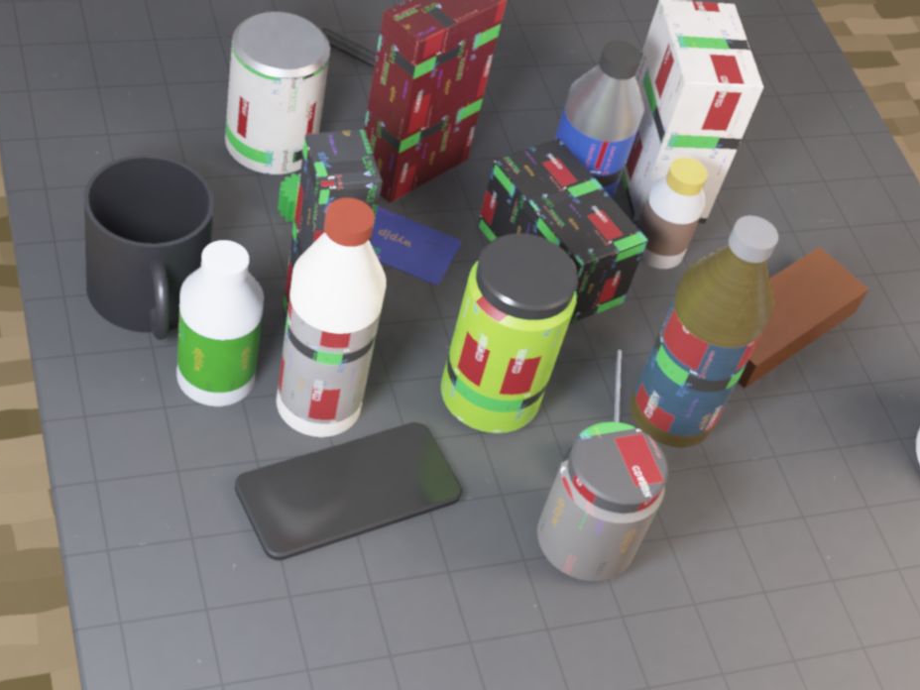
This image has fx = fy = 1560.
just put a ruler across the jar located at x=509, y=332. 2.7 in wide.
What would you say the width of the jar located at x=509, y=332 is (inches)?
2.7 in.
